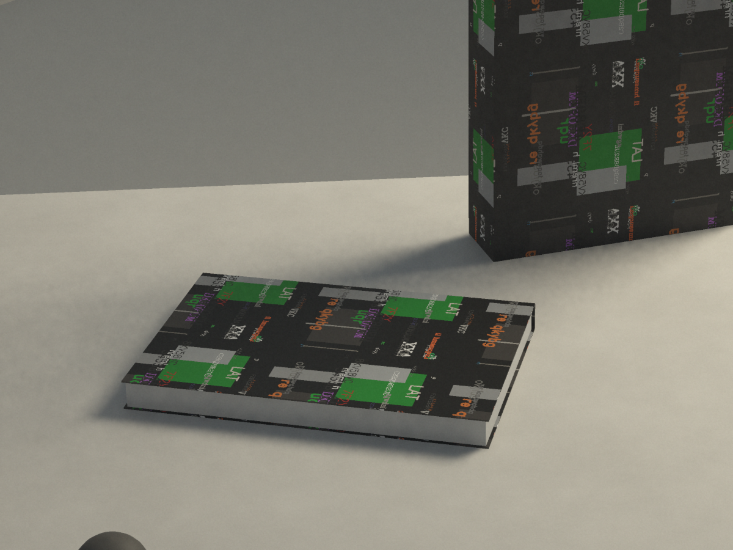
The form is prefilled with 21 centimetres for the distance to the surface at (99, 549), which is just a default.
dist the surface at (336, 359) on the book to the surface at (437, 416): 9.5 centimetres
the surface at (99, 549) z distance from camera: 103 centimetres
